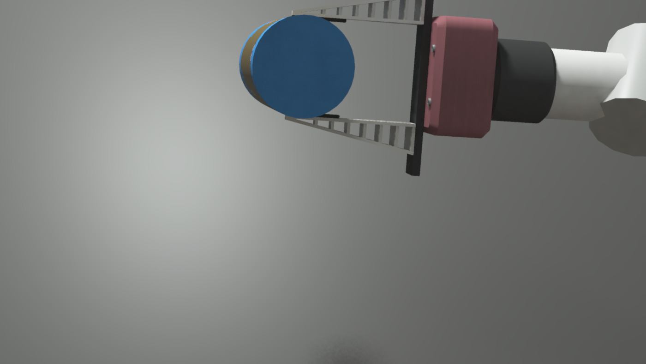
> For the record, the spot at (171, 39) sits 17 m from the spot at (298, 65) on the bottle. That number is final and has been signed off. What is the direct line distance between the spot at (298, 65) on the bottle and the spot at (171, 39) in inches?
17 m can't be right. It looks like about 16.7 in.
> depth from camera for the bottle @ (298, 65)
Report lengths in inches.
Around 26.5 in
